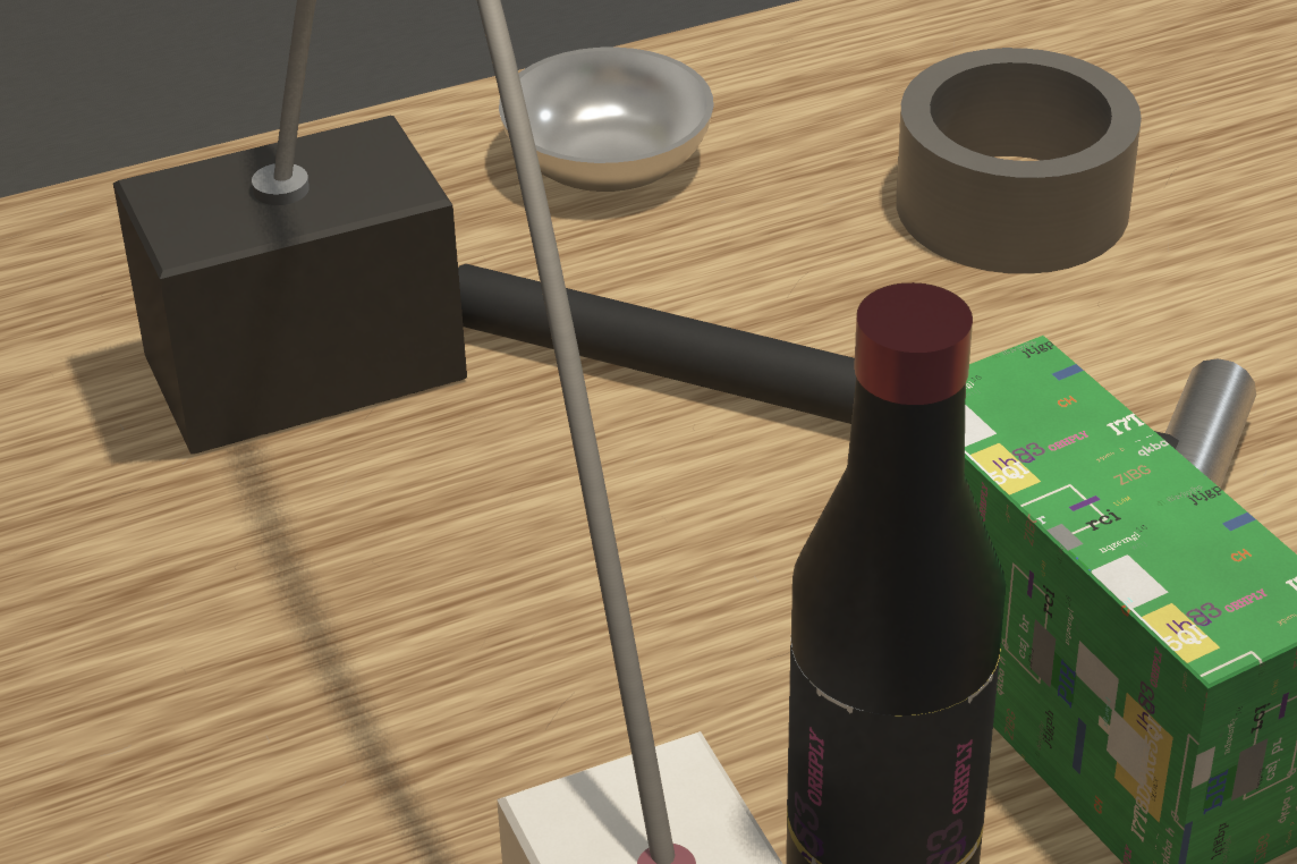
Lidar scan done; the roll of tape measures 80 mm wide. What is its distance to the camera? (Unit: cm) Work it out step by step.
Physical size: about 8.0 cm, as given
Endpoints: (899, 147), (1134, 173)
Size in the image = sqrt((1134 - 899)^2 + (173 - 147)^2) = 236 px
Focal length: about 2560 px
Distance from the camera = focal length * physical size / size in the image = 2560 * 8.0 / 236 = 86.8 cm
